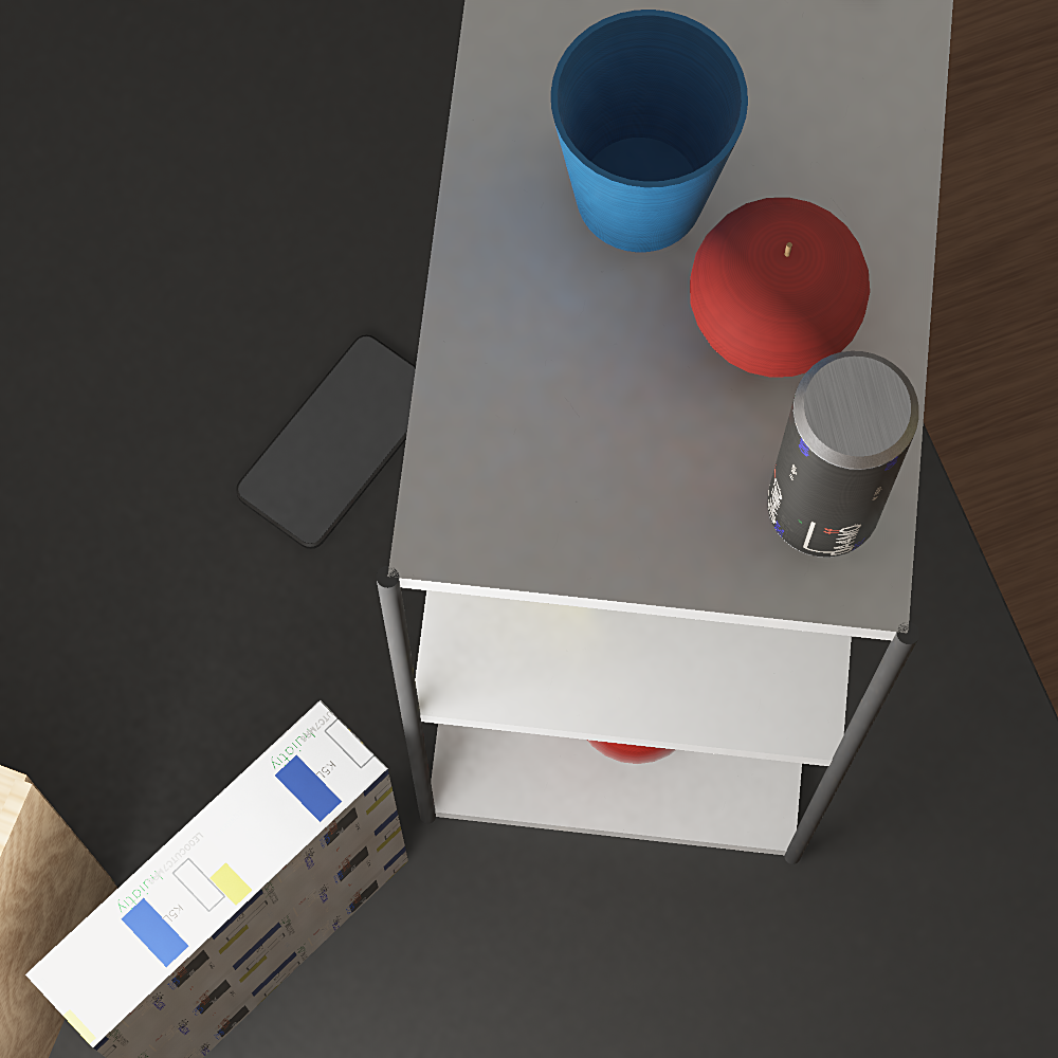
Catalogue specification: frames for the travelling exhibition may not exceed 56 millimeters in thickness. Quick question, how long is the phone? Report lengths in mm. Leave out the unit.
148

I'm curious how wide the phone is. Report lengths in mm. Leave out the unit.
72

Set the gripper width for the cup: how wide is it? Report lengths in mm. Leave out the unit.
86

